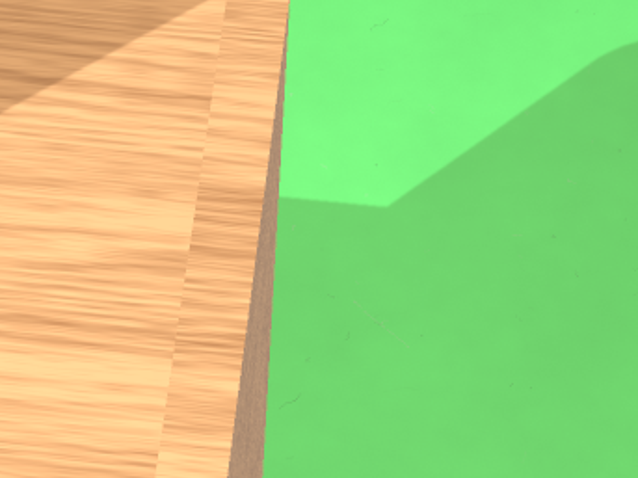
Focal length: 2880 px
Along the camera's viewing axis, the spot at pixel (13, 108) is 70.6 cm out.
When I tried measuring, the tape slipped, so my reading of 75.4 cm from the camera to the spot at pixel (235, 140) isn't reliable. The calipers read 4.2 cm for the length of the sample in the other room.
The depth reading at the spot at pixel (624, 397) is 107.1 cm.
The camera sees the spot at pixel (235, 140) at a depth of 70.3 cm.
